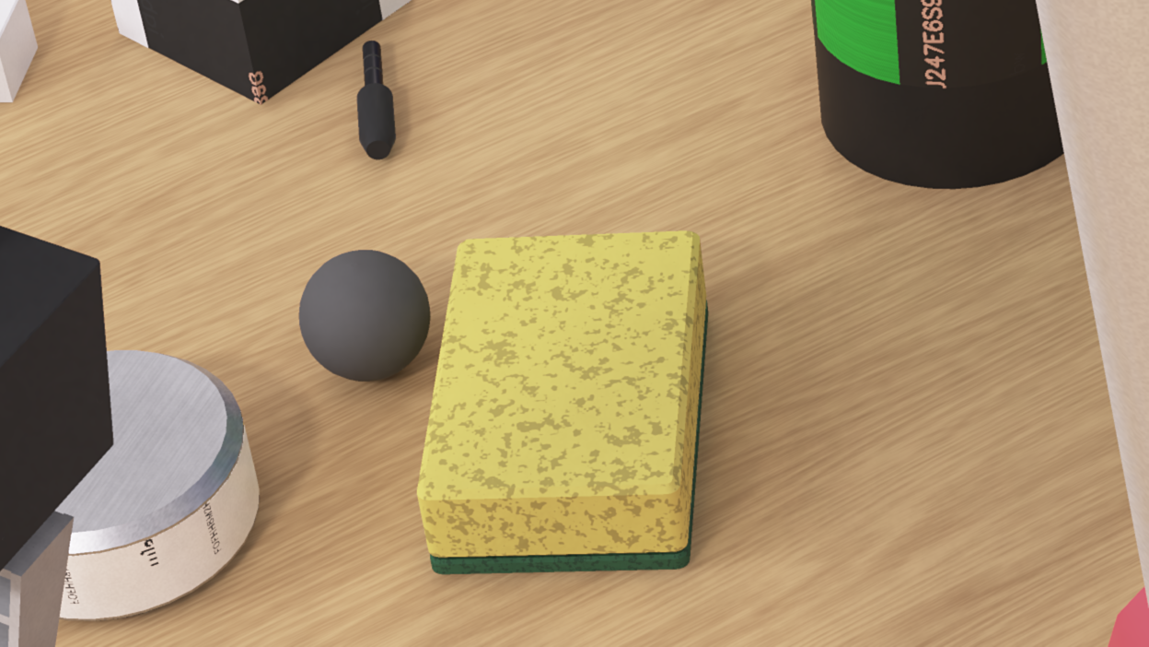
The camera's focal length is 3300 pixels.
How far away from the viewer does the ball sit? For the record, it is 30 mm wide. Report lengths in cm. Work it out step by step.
True size = 3.0 cm, as given
Edge pixels: (299, 315), (430, 315)
Size in pixels = 430 - 299 = 131 px
Distance = focal length * true size / size in pixels = 3300 * 3.0 / 131 = 75.6 cm
